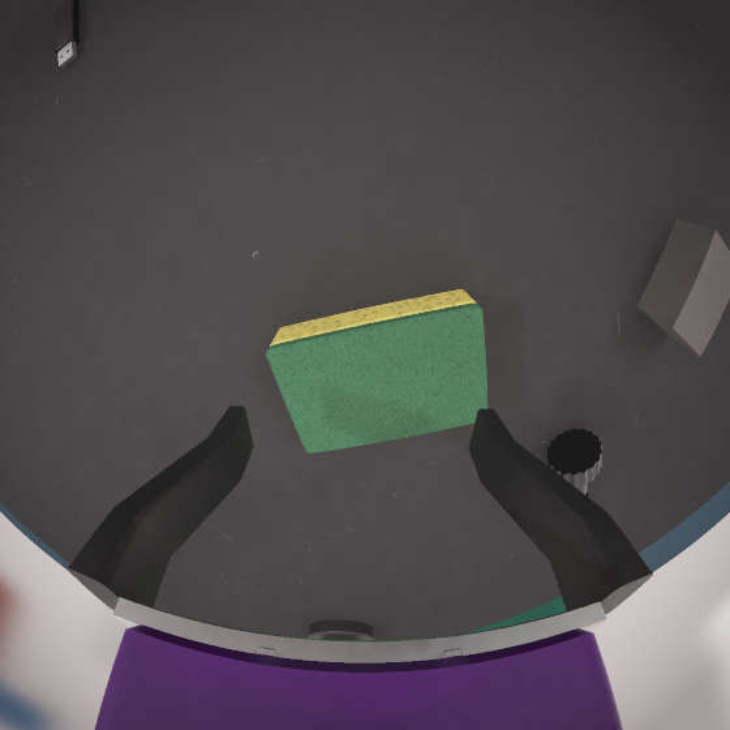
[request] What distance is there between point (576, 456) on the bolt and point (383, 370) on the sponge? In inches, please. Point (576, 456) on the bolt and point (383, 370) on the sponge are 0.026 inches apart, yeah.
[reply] 0.026 inches can't be right. It looks like about 5.6 inches.
